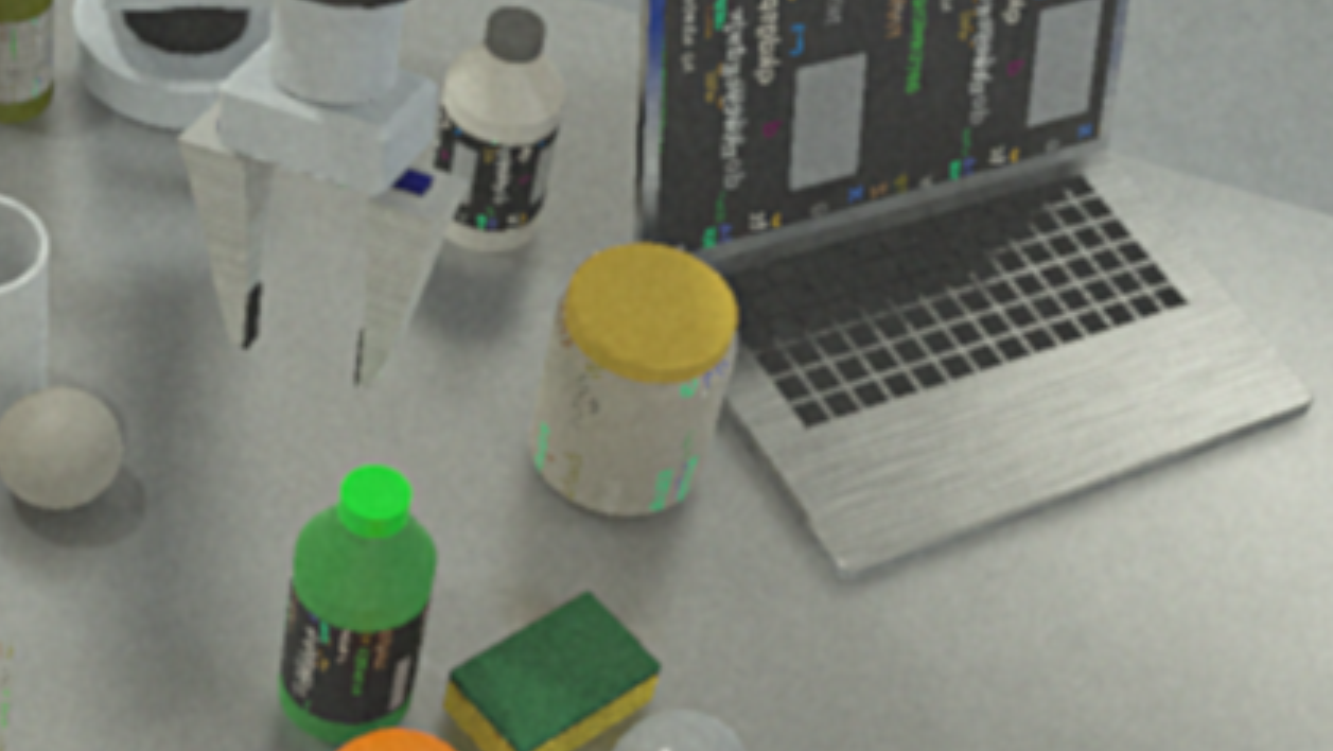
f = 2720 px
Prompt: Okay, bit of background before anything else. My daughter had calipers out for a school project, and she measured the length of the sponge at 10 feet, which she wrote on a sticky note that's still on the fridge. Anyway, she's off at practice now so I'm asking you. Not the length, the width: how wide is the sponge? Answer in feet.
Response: 0.2 feet

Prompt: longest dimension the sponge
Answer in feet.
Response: 10 feet can't be right. It looks like about 0.3 feet.

